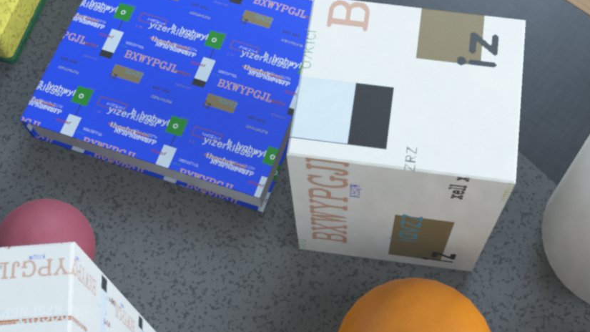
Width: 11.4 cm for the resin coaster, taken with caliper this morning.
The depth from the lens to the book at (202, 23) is 47.5 cm.
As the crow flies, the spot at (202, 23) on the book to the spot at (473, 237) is 17.9 cm.
